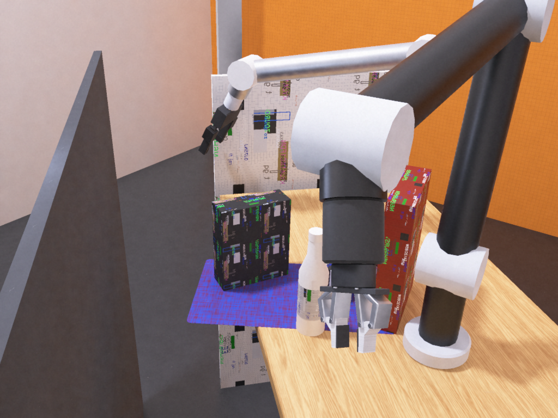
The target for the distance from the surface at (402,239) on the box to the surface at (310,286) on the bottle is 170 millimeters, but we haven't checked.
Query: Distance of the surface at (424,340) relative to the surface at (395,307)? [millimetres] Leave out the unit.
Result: 86
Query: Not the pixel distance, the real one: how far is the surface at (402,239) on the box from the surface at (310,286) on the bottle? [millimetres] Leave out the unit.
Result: 200
